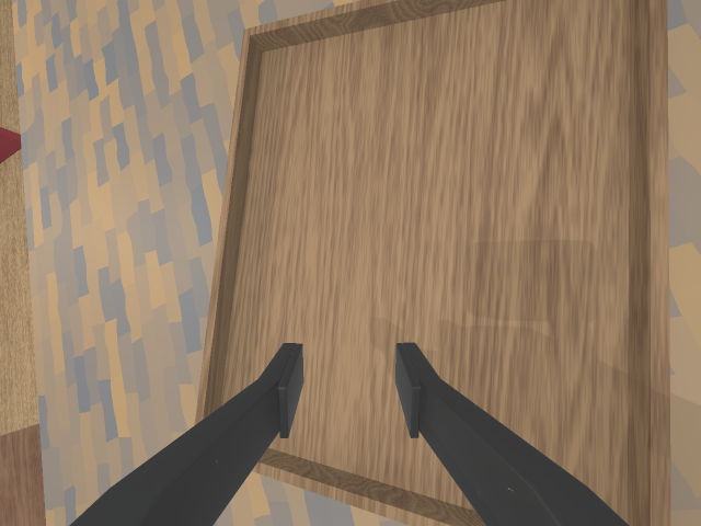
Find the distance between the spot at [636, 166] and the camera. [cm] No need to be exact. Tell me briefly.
Depth: 14 cm.
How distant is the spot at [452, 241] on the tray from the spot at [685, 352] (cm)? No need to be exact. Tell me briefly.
Approximately 12 cm.
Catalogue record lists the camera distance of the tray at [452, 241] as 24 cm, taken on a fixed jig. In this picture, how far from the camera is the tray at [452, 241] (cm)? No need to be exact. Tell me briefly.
24 cm from the camera.
